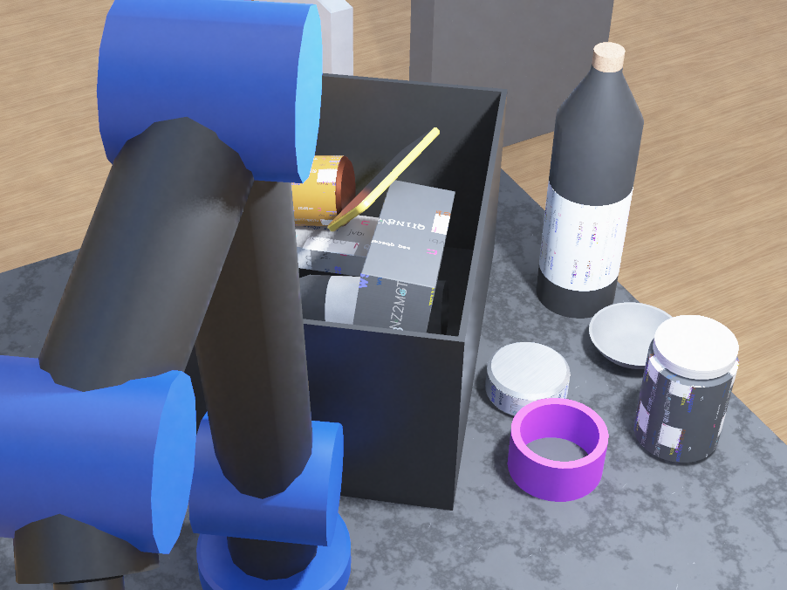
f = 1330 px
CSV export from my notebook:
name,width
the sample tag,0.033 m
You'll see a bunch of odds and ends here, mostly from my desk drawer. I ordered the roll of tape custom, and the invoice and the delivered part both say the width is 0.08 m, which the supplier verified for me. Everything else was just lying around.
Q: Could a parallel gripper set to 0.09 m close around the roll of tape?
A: Yes
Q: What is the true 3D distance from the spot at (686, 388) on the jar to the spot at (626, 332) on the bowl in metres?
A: 0.19 m
